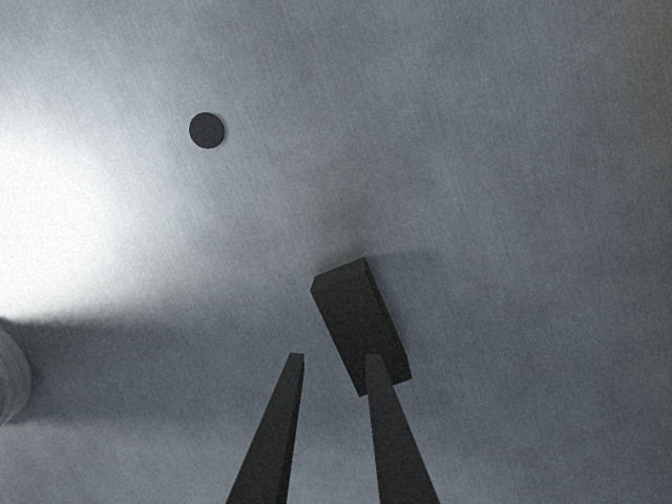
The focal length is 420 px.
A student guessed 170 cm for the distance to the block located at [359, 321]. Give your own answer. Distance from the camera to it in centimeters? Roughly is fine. The camera is separated from the block located at [359, 321] by 25 cm.
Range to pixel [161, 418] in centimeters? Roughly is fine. Pixel [161, 418] is at a depth of 31 cm.
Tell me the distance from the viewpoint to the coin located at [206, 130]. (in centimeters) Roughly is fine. The camera sees the coin located at [206, 130] at a depth of 26 cm.
